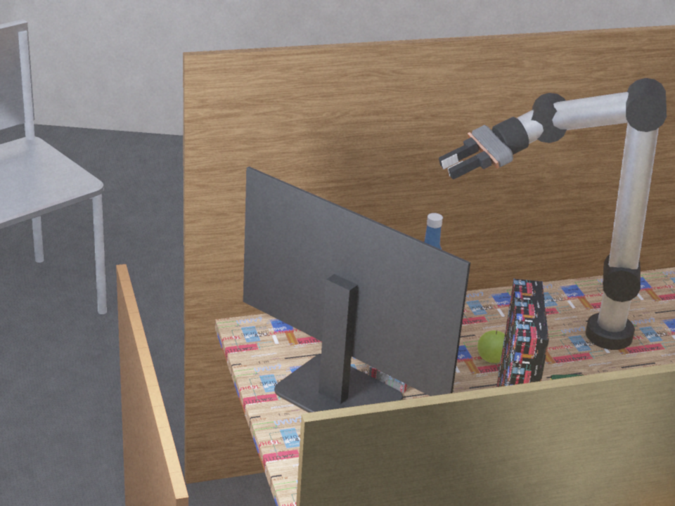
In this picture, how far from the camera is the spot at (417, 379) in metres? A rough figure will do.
2.4 meters
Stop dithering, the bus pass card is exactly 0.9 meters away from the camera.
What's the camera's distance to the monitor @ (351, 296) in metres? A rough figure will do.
2.4 meters
